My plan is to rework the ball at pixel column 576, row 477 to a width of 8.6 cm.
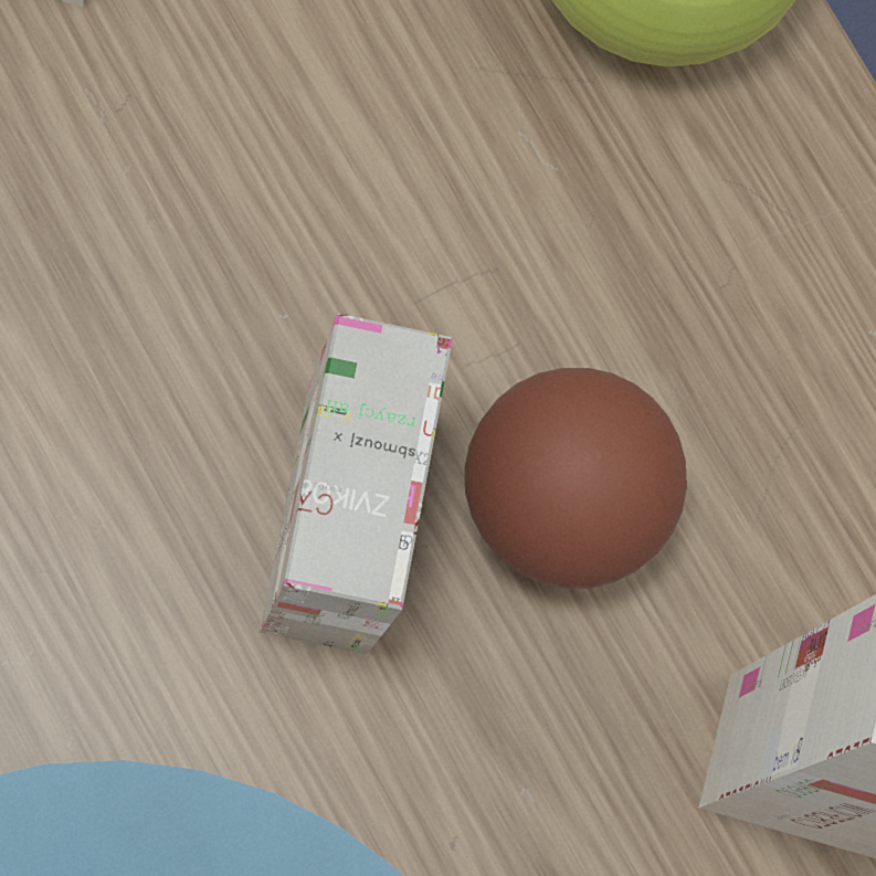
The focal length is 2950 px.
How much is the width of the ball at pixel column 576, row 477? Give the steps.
Depth ≈ 74.3 cm
Opposite edges: (465, 478), (686, 478)
Apparent span = 686 − 465 = 221 px
Physical span = depth × apparent span ÷ focal length = 74.3 × 221 ÷ 2950 = 5.6 cm
